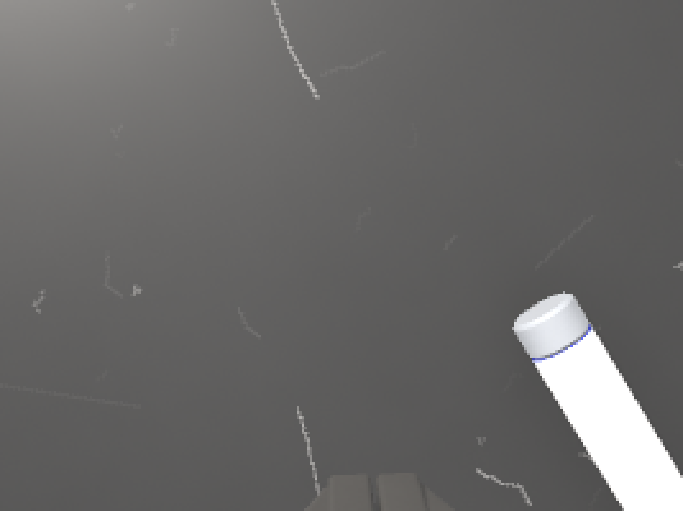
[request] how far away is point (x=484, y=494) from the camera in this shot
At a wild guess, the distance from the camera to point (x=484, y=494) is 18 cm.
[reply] 22.1 cm.
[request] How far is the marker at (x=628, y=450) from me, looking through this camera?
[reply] 20.4 cm.
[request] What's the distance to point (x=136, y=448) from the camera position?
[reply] 21.9 cm.
